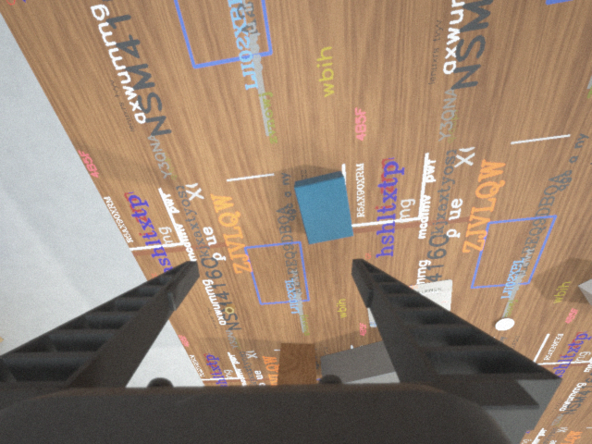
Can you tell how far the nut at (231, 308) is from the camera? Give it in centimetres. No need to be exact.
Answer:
24
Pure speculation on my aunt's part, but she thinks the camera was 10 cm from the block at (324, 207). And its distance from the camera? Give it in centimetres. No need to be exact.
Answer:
17
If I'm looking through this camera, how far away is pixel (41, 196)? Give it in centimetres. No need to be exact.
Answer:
94
